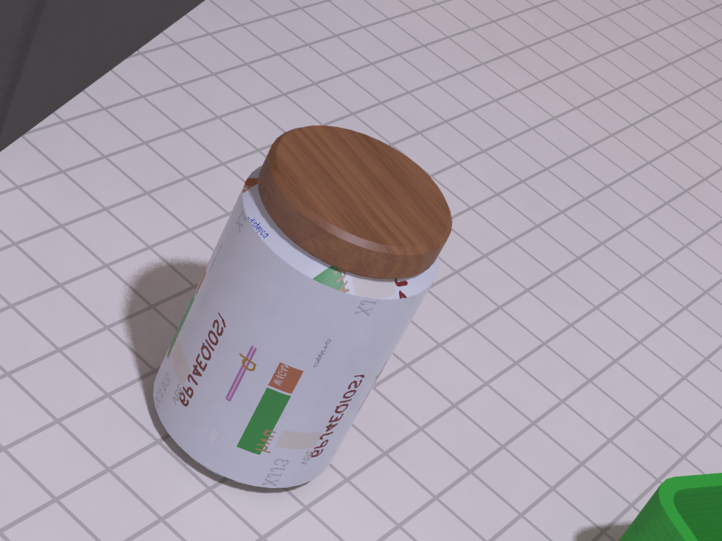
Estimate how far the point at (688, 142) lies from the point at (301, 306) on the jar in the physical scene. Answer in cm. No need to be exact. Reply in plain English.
Roughly 51 cm in a straight line.
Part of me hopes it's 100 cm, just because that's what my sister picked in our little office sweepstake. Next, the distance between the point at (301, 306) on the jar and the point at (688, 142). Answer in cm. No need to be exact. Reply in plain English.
Straight line: 51 cm.
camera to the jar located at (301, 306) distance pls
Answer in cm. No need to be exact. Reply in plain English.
Around 57 cm.
